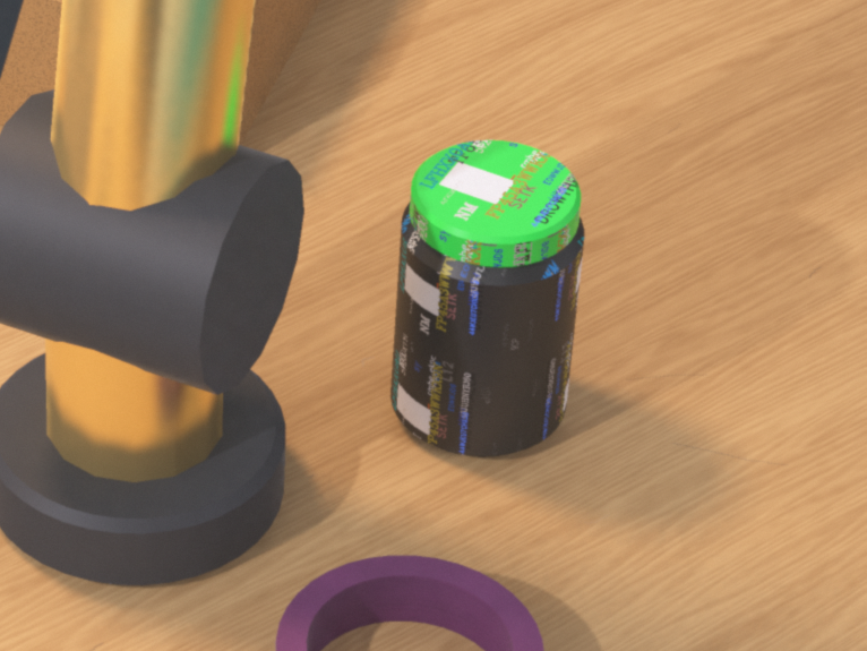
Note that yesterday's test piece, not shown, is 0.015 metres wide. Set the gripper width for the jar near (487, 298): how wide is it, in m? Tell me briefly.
Around 0.07 metres across.
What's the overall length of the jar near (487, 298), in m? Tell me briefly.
That's around 0.13 metres.
